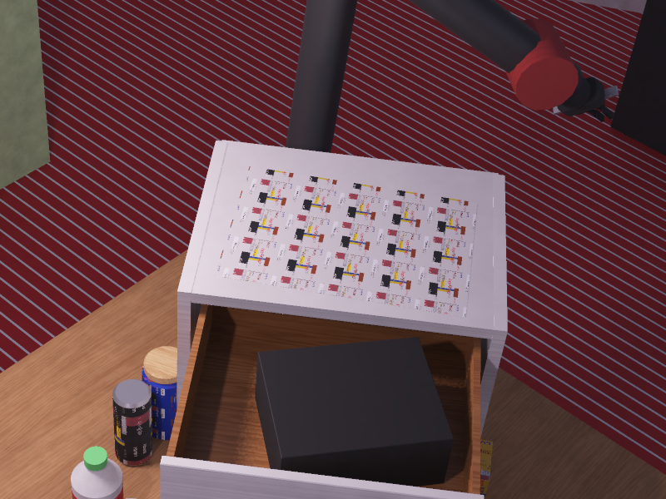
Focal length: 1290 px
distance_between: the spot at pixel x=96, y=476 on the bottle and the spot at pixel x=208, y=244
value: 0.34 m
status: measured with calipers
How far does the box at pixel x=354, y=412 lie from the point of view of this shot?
1.34 m
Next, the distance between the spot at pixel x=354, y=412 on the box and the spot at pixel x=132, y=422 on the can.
0.45 m
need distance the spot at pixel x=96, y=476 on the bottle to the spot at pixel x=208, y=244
0.34 m
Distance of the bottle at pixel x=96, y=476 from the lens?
1.59 m
